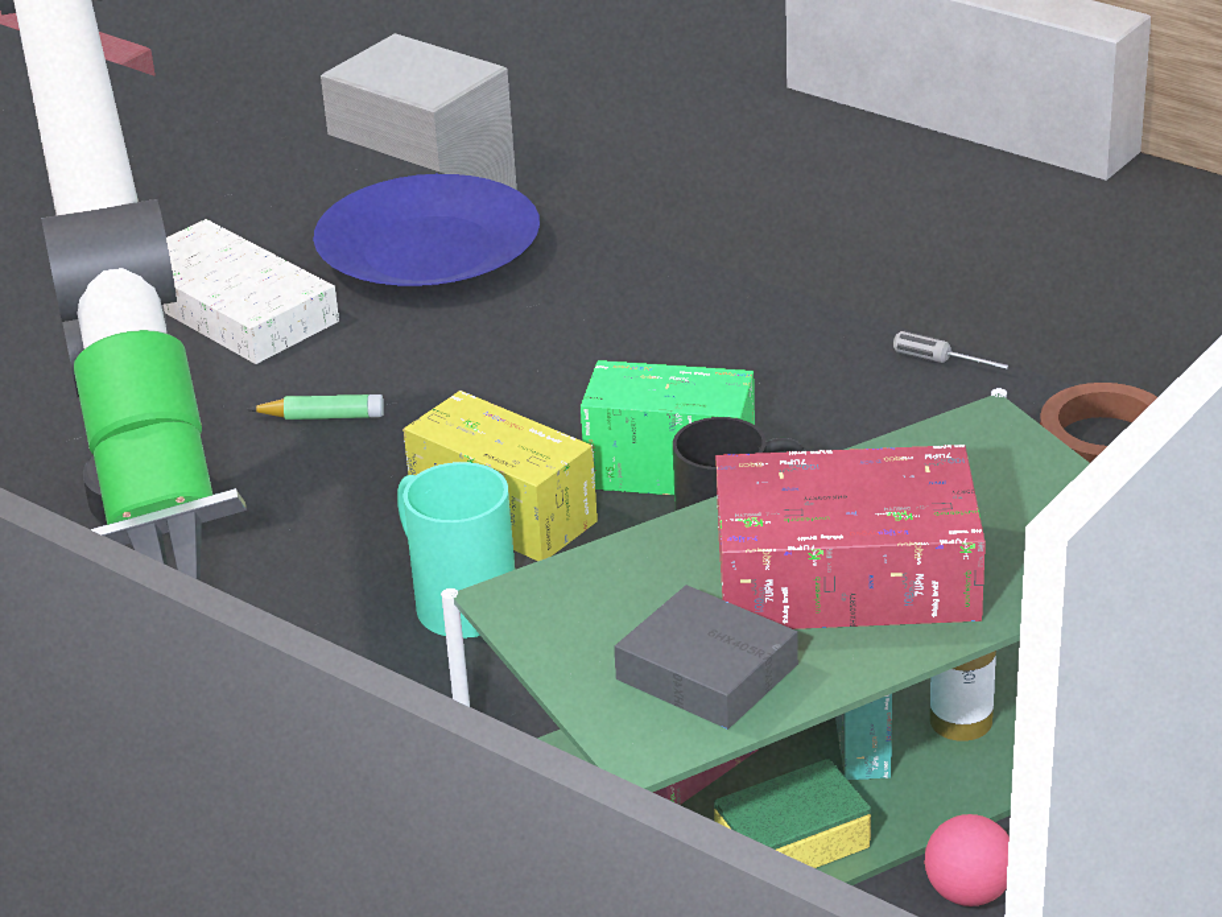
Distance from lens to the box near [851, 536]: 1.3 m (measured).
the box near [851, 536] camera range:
1.3 m
